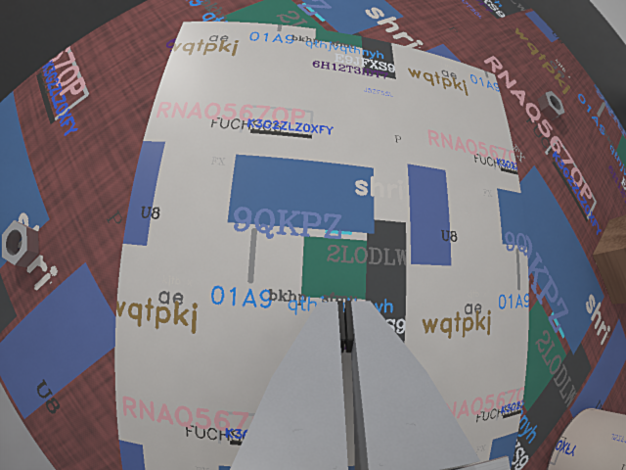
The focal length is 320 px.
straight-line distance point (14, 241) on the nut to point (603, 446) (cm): 34
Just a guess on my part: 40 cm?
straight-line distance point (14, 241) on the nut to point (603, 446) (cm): 34
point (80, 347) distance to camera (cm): 11
